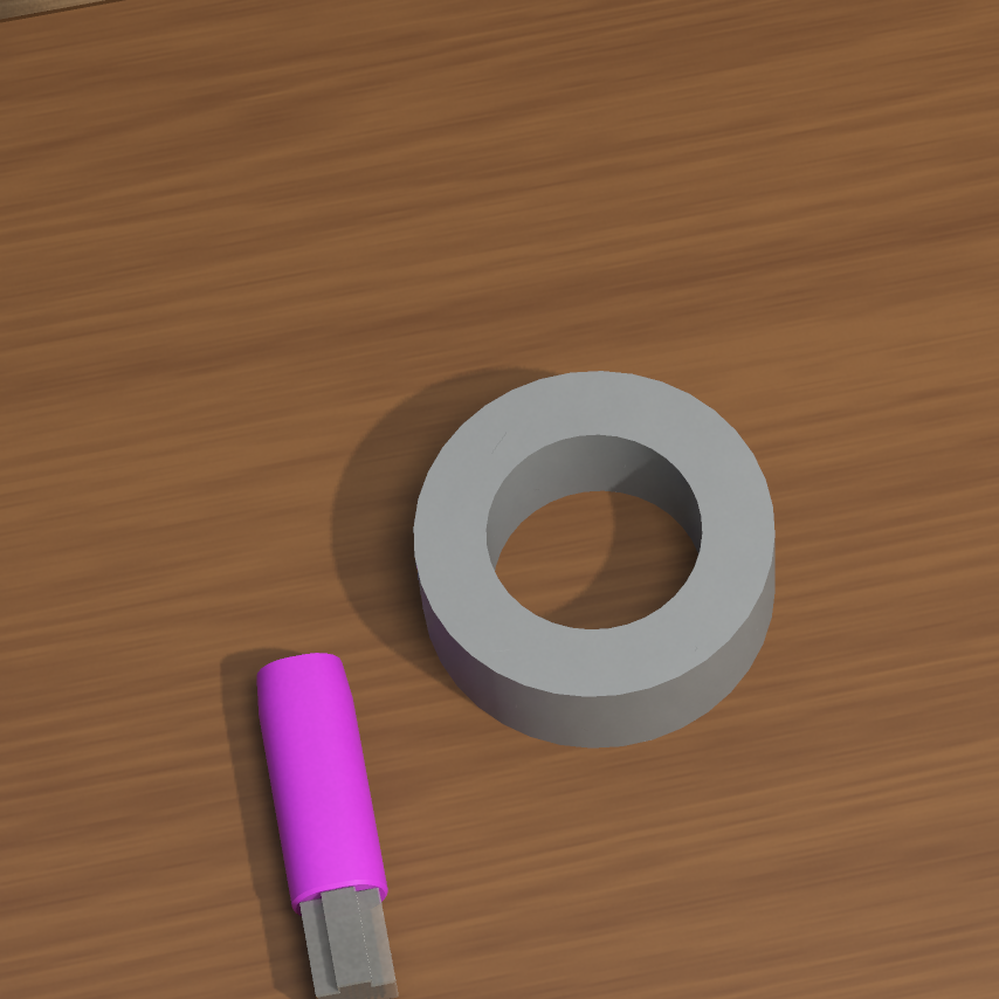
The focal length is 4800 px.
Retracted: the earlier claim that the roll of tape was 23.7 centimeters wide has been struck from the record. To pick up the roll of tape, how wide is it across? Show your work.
Distance ≈ 70.8 cm
Edges: (415, 559), (774, 559)
Span in the image = 774 - 415 = 359 px
Physical span = distance × span in the image / focal length = 70.8 × 359 / 4800 = 5.3 cm
